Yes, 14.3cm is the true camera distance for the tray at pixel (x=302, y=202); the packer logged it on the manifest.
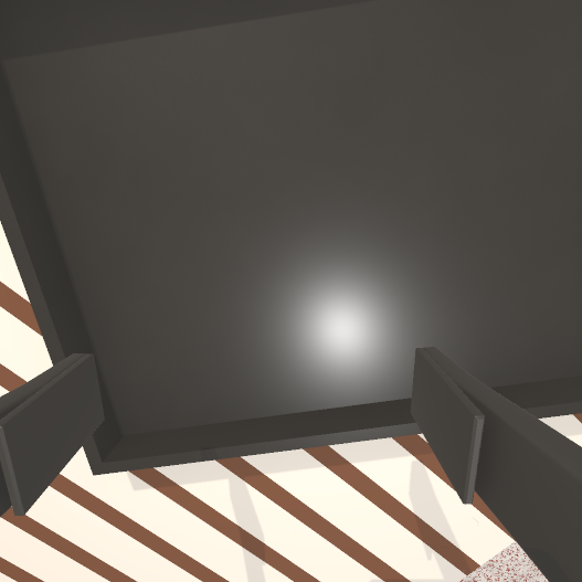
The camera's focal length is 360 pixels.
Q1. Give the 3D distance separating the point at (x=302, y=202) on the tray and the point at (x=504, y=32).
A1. 9.1cm.

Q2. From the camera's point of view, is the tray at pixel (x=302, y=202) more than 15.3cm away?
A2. No.

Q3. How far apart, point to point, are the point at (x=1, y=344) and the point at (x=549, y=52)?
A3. 24.8cm.

